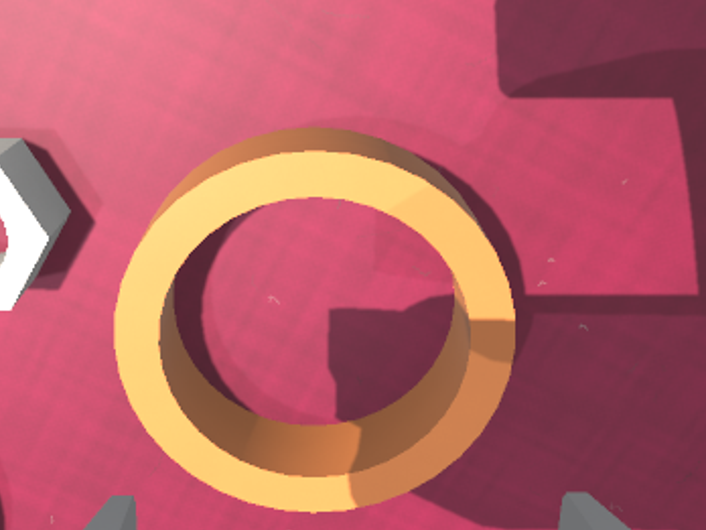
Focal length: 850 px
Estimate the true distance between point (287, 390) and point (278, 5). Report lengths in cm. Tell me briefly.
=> That's roughly 10.5 cm.
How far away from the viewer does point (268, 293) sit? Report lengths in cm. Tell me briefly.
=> Estimated at 22.8 cm.
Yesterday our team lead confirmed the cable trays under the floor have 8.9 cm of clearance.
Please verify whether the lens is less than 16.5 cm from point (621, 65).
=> No
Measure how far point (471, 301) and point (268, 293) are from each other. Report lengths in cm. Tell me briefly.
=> Approximately 5.6 cm.
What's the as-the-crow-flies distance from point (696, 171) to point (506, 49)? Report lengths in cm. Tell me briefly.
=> Around 5.9 cm.
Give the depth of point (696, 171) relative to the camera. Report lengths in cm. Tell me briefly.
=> I'd estimate 22.1 cm.
